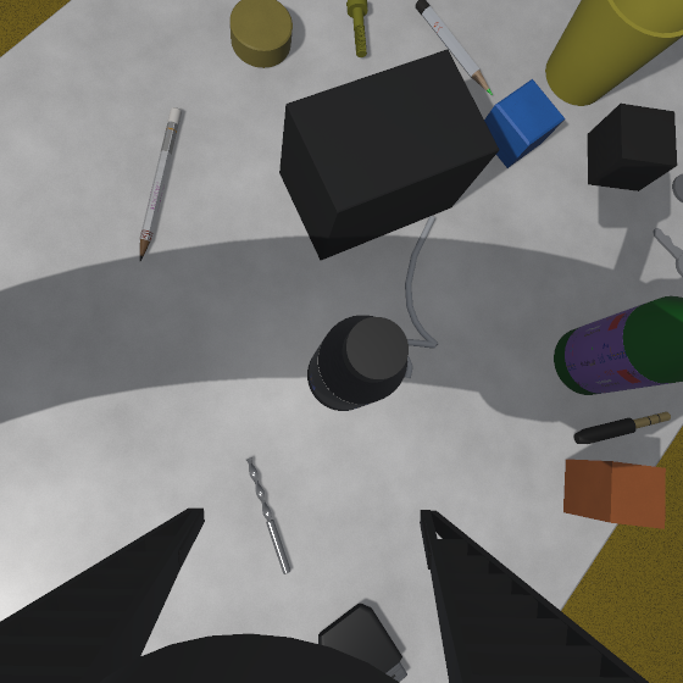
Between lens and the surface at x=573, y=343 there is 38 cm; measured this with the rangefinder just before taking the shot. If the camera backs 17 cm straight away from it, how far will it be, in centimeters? 55
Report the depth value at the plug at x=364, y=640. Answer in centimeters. 34.3
